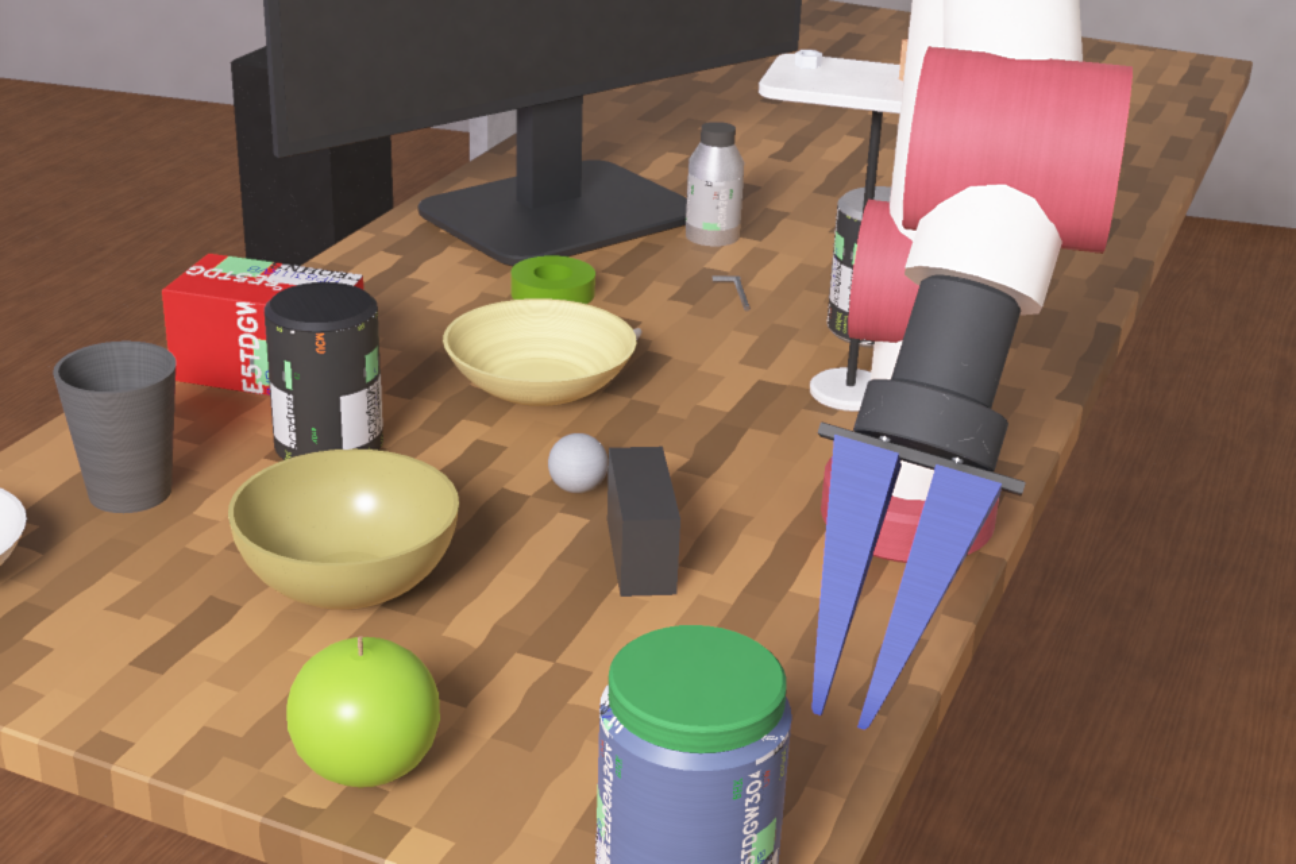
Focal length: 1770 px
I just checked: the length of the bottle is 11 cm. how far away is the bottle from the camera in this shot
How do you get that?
True size = 11.0 cm (from the question)
Edges: (712, 245), (718, 122)
Size in the image = sqrt((718 - 712)**2 + (245 - 122)**2) = 123 px
Distance from the camera = focal length * true size / size in the image = 1770 * 11.0 / 123 = 158.3 cm
